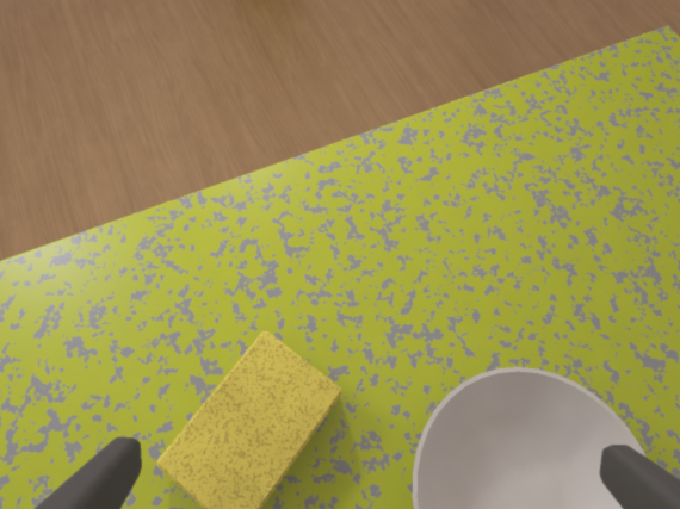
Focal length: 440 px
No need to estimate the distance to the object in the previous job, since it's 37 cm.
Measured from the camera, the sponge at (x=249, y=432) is 29 cm away.
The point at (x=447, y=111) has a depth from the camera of 45 cm.
